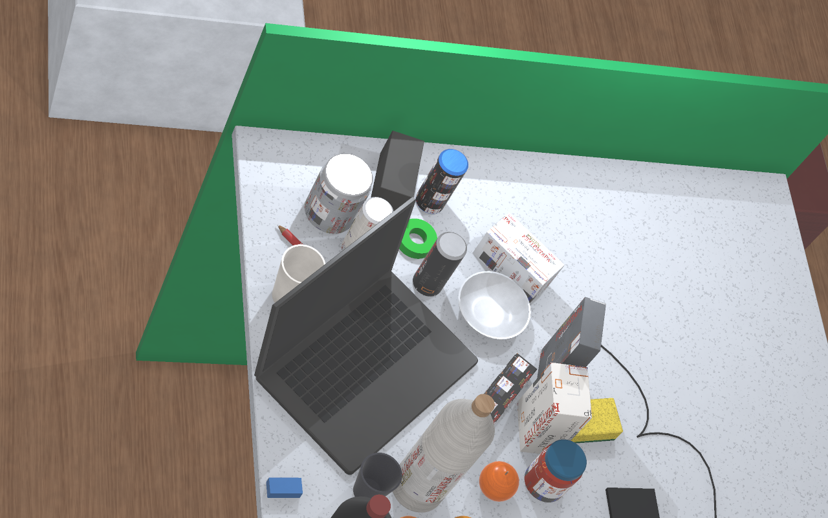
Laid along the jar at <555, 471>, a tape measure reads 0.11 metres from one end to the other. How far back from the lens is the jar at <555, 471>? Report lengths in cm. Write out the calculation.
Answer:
Real size ~ 11.0 cm (your figure)
Edge pixels: (531, 494), (579, 446)
Size in pixels = sqrt((579 - 531)**2 + (494 - 446)**2) = 68 px
Focal length ~ 1720 px
Depth = focal length * real size / size in pixels = 1720 * 11.0 / 68 = 278.2 cm
